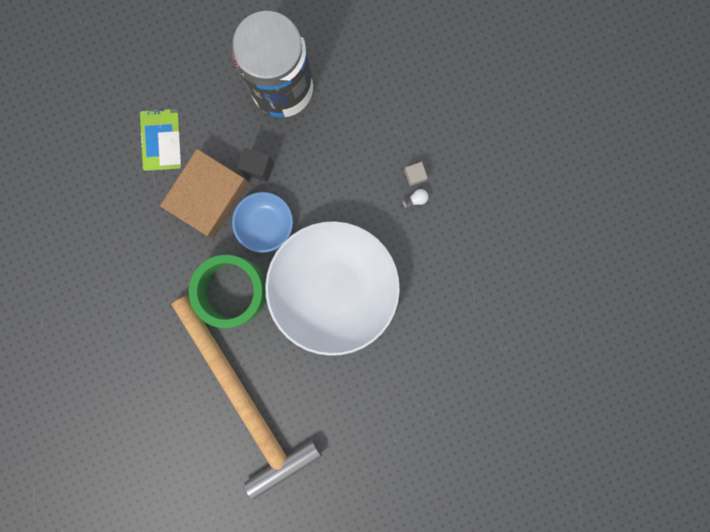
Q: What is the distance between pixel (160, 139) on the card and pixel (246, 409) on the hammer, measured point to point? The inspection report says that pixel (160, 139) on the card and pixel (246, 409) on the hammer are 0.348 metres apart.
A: 0.348 metres
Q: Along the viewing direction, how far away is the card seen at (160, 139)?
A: It's 0.71 metres away.
